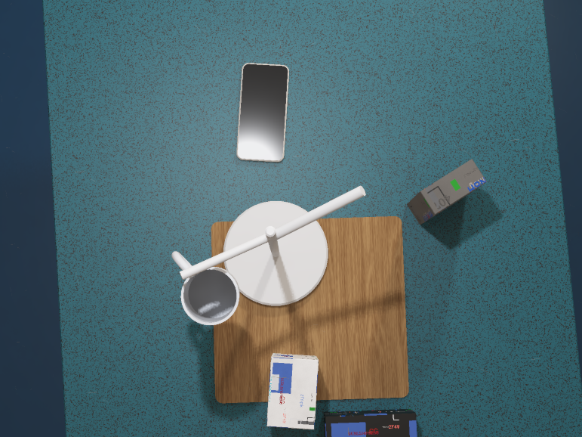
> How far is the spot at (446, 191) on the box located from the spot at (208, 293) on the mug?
It comes to 0.36 metres.
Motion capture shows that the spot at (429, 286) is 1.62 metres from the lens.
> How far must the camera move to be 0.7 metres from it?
It works out to 0.92 metres.
